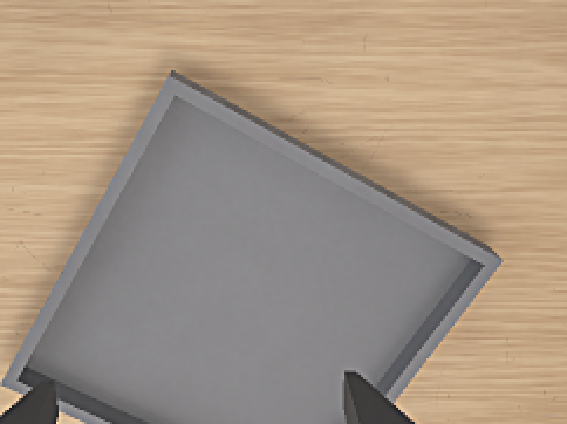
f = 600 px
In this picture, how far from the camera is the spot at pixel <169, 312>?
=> 10.3 in from the camera.
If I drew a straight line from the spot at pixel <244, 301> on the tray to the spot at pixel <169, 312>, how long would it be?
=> It comes to 1.3 in.
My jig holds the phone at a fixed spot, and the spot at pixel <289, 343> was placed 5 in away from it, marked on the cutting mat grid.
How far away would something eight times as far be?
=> Going by the figure you gave, it's 40 in.
